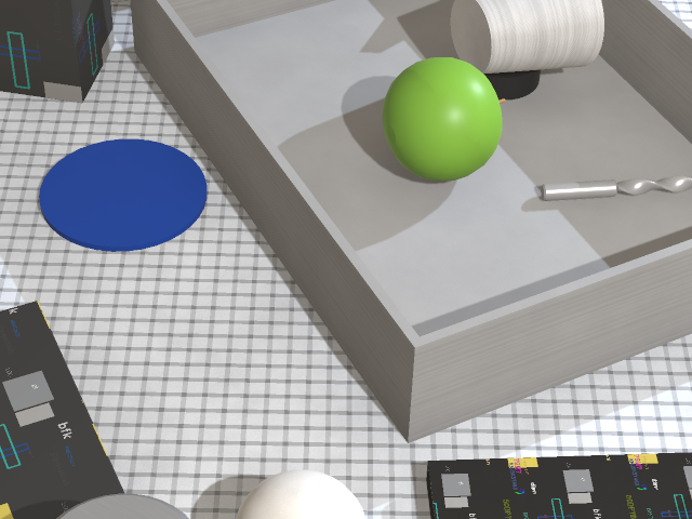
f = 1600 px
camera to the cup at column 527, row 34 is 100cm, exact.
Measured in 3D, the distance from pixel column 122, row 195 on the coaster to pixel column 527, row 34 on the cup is 27.1cm.
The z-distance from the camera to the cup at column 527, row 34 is 100cm.
